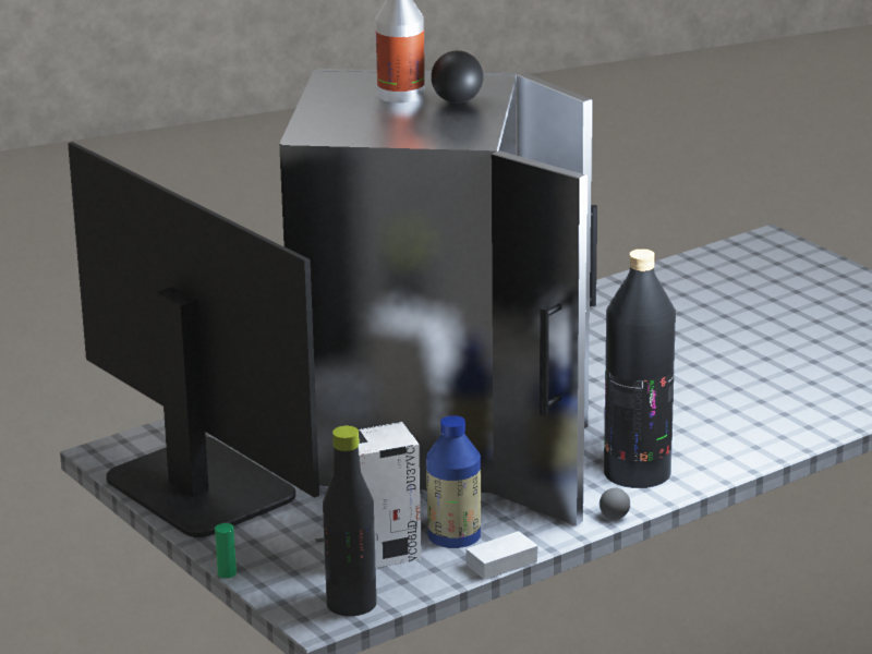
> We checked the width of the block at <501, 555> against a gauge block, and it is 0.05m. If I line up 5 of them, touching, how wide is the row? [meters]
0.25m
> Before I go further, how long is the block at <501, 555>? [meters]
0.1m
